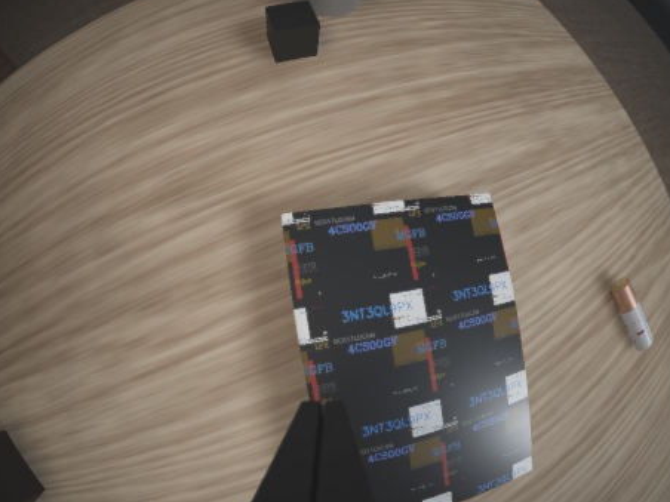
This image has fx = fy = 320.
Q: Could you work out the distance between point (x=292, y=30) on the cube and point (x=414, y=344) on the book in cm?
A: 21.7 centimeters
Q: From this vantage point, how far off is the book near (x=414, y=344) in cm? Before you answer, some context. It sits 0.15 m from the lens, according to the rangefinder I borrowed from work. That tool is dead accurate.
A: 15 centimeters
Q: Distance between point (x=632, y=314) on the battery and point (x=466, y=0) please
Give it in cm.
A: 35.6 centimeters
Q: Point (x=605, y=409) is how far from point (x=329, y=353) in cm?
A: 24.7 centimeters
